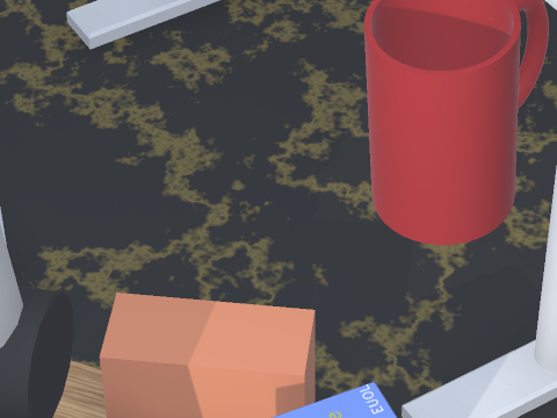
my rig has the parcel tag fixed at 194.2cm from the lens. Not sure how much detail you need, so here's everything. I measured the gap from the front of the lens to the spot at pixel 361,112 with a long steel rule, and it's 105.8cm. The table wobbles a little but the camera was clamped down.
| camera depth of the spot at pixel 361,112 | 105.8cm |
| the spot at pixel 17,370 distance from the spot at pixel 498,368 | 26.6cm |
